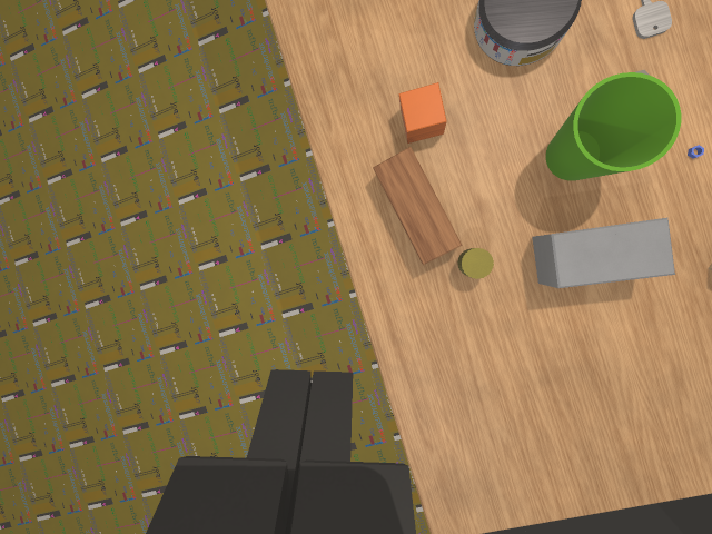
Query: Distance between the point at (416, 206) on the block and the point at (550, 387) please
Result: 8.7 inches
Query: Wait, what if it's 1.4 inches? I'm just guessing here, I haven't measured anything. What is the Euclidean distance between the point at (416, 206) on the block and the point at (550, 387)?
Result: 8.7 inches
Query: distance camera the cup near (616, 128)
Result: 12.1 inches
